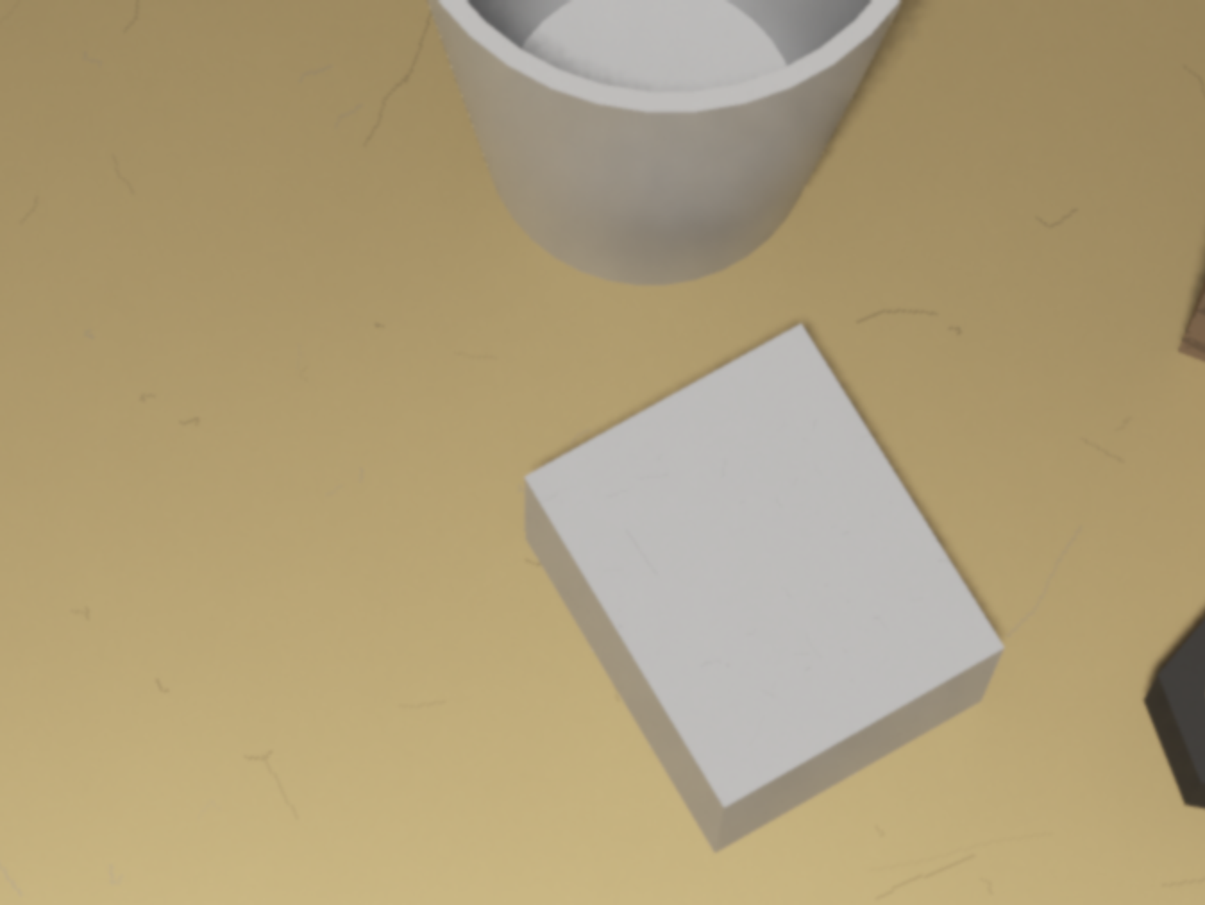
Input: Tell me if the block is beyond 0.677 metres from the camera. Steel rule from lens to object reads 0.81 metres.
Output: Yes
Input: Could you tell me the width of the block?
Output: About 0.071 metres
